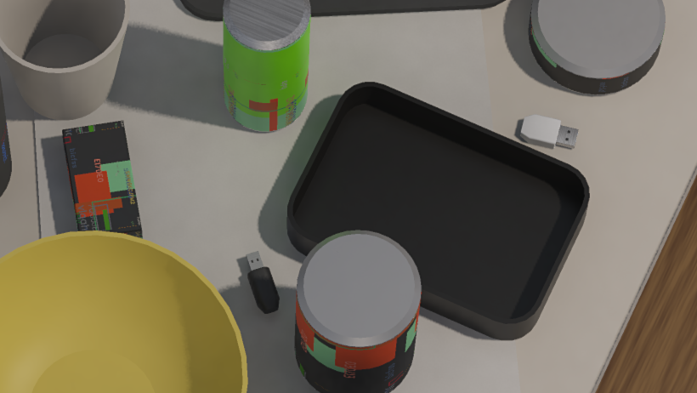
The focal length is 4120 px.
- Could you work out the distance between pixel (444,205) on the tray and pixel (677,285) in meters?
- 0.73 m.
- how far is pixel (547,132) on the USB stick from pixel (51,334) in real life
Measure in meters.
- 0.34 m.
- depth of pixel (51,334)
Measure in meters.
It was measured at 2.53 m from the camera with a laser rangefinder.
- 2.53 m.
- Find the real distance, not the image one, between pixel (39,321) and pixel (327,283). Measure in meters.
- 0.2 m.
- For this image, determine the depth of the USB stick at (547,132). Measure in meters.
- 2.59 m.
